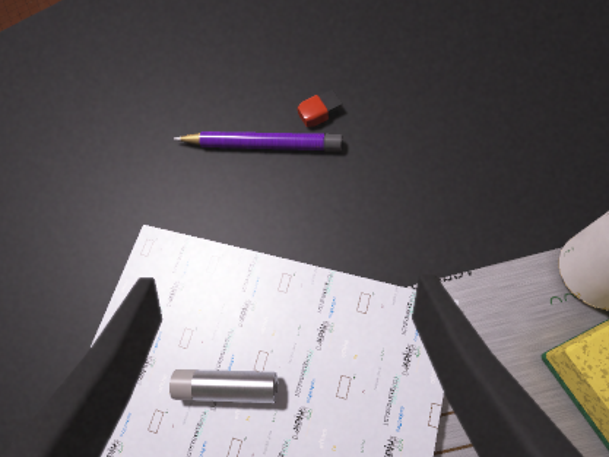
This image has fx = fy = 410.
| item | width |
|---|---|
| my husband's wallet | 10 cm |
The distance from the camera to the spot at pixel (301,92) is 36 cm.
